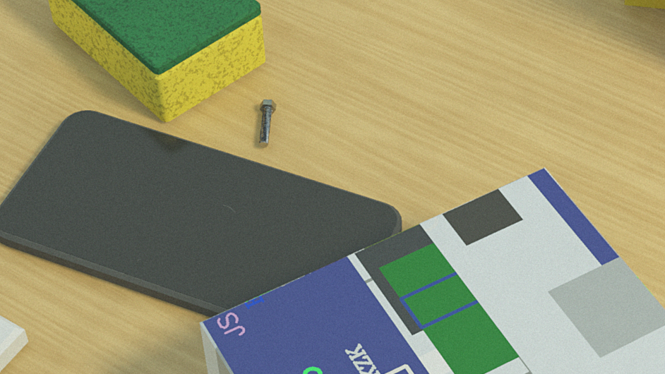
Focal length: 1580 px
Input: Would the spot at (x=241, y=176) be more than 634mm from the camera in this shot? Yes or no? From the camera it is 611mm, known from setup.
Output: No.
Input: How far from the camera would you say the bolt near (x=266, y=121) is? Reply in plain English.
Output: The camera is separated from the bolt near (x=266, y=121) by 634mm.
